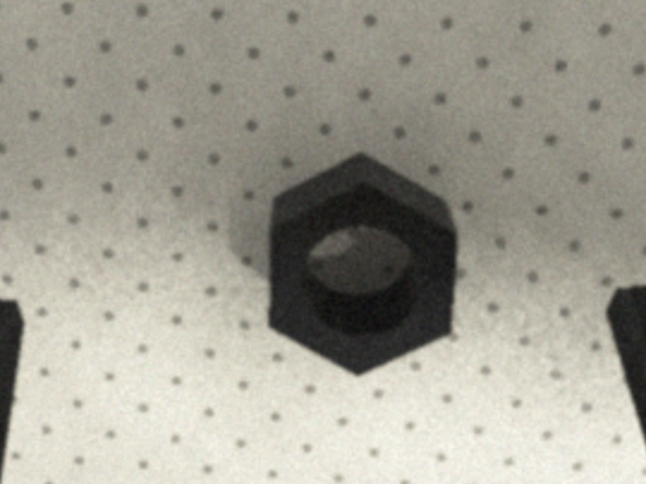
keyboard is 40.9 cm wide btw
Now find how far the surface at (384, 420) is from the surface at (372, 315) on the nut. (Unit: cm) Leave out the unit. 3.6
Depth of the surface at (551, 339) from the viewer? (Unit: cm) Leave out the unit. 23.9
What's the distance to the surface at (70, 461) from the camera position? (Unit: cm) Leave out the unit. 25.2
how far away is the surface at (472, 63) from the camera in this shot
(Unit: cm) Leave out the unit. 21.4
